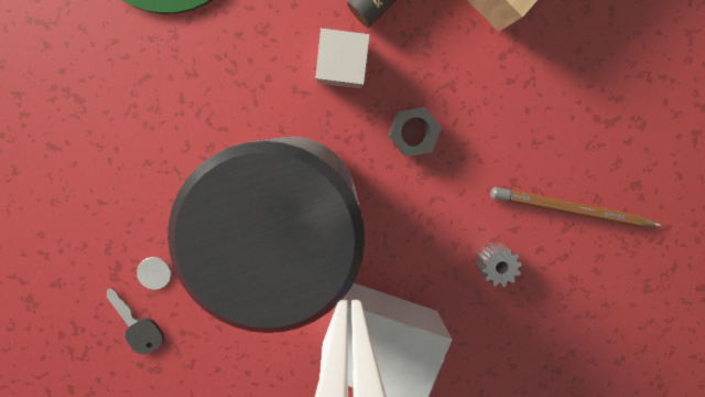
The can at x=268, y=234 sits 16.8 cm from the camera.
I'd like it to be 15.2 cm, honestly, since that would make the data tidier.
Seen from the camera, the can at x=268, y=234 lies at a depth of 16.8 cm.
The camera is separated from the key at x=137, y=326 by 28.3 cm.
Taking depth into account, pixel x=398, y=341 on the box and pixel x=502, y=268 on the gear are 8.1 cm apart.
